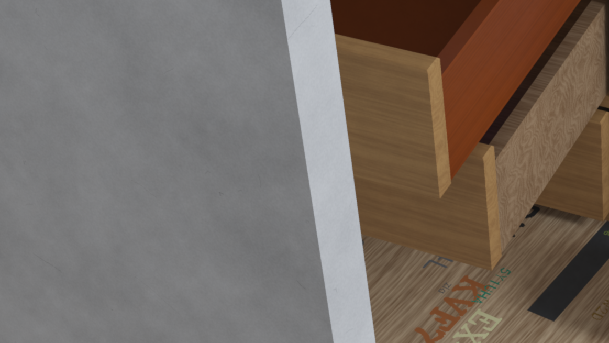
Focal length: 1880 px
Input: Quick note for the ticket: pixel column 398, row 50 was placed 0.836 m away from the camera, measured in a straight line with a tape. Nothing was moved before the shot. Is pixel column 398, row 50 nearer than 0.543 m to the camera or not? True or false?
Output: false
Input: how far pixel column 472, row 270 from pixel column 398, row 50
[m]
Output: 0.286
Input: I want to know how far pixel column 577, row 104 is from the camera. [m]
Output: 1.015
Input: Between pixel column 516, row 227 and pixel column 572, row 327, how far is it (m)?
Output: 0.102
